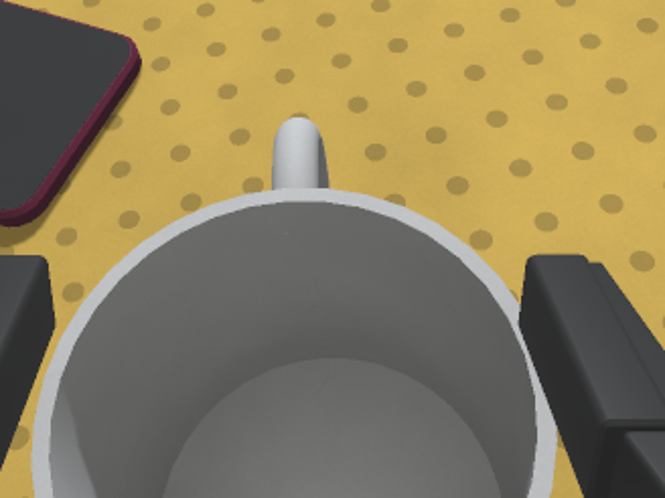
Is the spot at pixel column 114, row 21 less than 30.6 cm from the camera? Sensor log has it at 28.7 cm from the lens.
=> yep
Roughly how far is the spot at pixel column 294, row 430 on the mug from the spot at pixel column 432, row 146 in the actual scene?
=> The straight-line distance between the spot at pixel column 294, row 430 on the mug and the spot at pixel column 432, row 146 is 8.6 cm.
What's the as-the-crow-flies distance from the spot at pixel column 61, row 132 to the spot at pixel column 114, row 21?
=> The Euclidean distance from the spot at pixel column 61, row 132 to the spot at pixel column 114, row 21 measures 5 cm.
